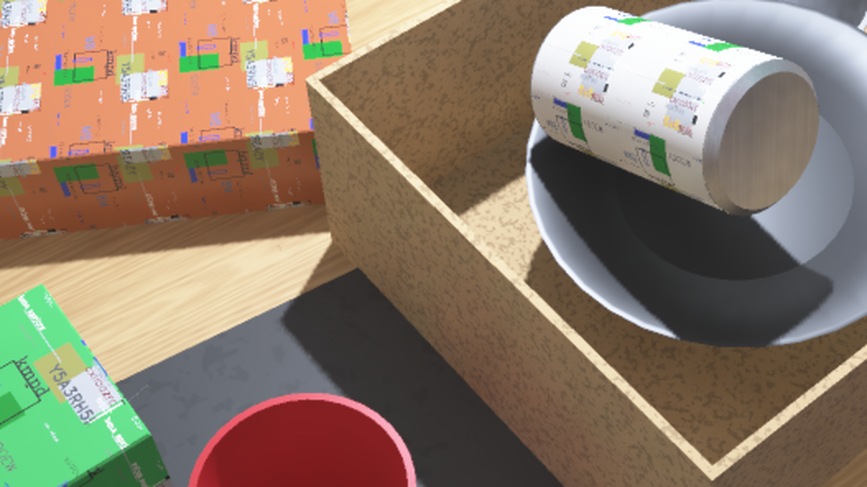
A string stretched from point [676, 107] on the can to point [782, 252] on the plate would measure 11 centimeters.
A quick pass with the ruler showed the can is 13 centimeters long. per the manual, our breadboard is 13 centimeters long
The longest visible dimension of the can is 13 centimeters.
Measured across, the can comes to 6 centimeters.
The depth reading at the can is 53 centimeters.
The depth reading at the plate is 61 centimeters.
